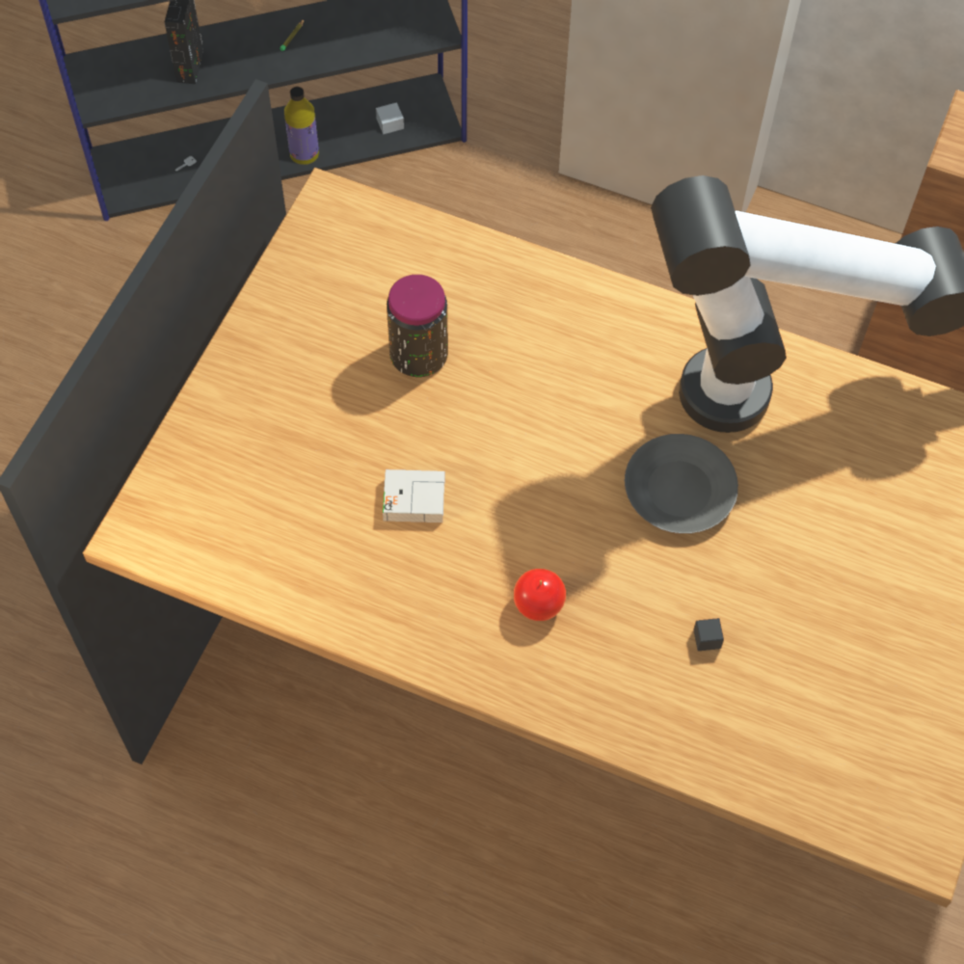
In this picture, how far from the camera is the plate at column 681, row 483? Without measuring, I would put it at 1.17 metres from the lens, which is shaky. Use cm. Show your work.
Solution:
Physical size ≈ 15.8 cm
Opposite edges: (625, 483), (737, 483)
Size in pixels = 737 - 625 = 112 px
Focal length ≈ 1720 px
Depth = focal length × physical size / size in pixels = 1720 × 15.8 / 112 = 242.6 cm
